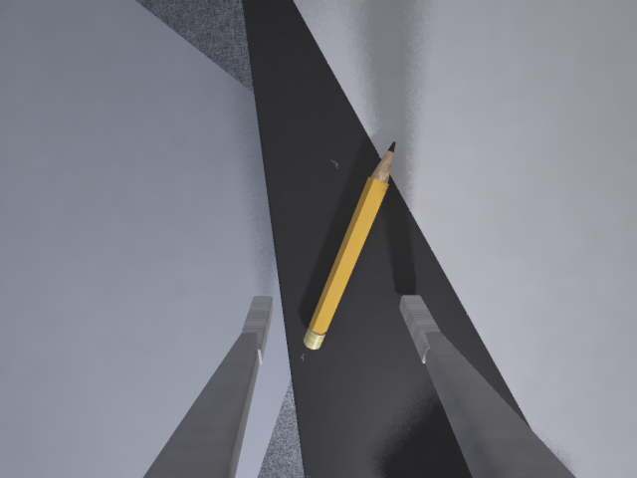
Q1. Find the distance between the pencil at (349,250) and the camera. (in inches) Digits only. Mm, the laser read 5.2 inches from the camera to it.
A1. 5.2

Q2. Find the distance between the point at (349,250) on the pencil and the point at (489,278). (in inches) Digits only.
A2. 2.9

